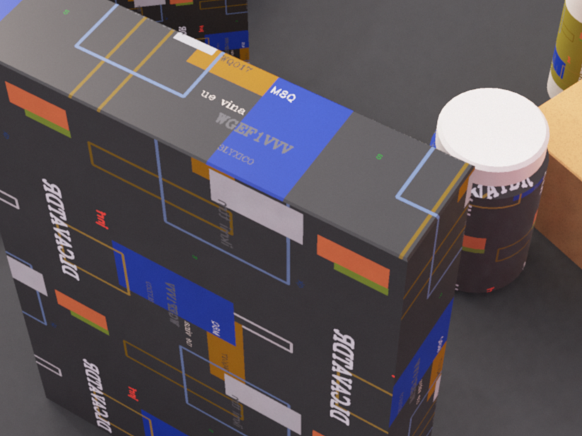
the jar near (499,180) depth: 27.2 inches
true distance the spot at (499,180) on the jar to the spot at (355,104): 7.3 inches
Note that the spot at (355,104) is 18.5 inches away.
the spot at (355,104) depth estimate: 18.5 inches
